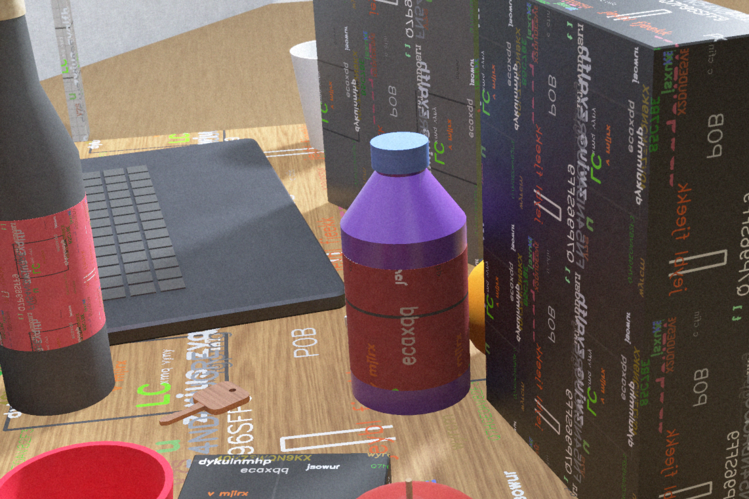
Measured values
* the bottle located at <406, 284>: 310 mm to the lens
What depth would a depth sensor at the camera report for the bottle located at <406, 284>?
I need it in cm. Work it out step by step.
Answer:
Distance ≈ 31.0 cm (from the question)
Answer: 31.0 cm
